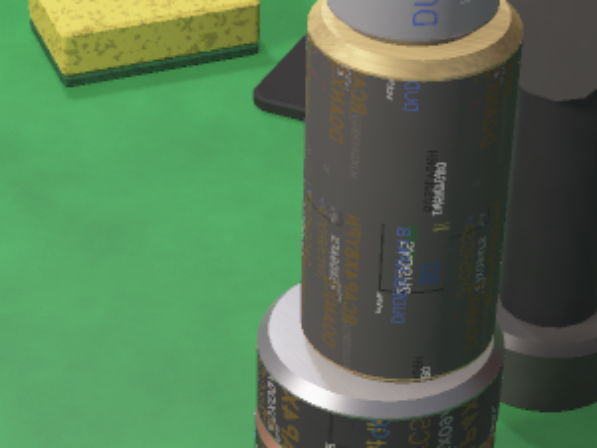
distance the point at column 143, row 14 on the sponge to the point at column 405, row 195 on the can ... 430 millimeters
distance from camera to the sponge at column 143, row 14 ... 1033 millimeters
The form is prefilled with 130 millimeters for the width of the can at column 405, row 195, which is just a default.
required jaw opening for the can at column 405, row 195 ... 64 millimeters
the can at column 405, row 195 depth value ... 634 millimeters
